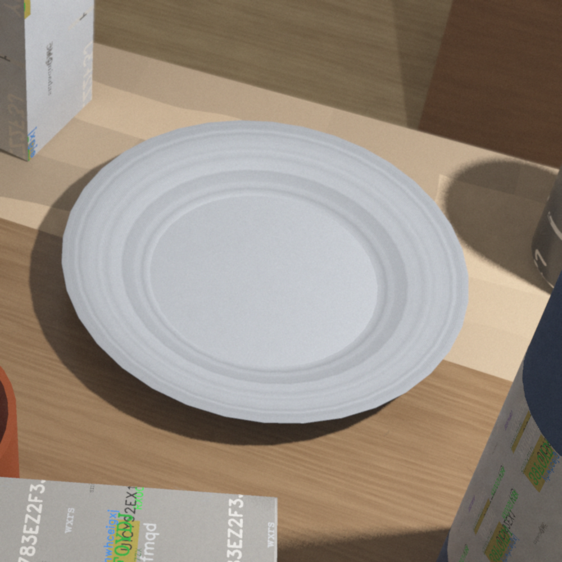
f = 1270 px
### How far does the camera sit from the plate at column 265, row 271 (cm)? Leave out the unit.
65.9

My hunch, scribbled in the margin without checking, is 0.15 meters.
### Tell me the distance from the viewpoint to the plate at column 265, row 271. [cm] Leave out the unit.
65.9

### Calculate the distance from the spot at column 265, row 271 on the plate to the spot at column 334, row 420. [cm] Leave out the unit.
9.5

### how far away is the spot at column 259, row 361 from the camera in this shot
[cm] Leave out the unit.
61.9

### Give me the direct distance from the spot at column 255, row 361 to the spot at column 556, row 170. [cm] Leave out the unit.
24.2

